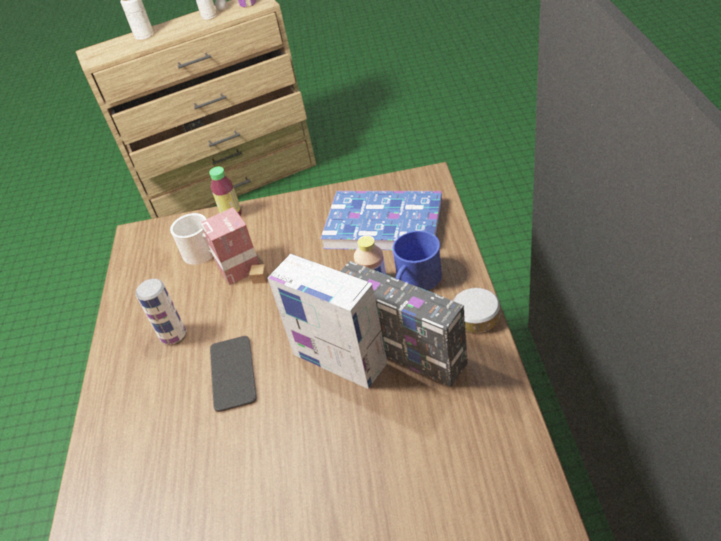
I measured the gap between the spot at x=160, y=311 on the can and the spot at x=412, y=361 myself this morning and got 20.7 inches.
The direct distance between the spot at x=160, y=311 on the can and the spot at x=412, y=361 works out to 20.7 inches.
